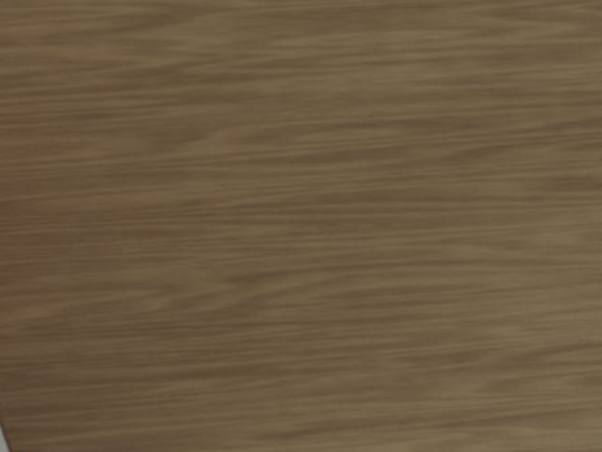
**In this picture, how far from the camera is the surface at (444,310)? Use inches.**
27 inches

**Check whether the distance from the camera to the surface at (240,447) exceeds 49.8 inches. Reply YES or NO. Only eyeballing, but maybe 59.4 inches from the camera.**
NO

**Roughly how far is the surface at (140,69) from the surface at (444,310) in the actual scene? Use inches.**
6.5 inches

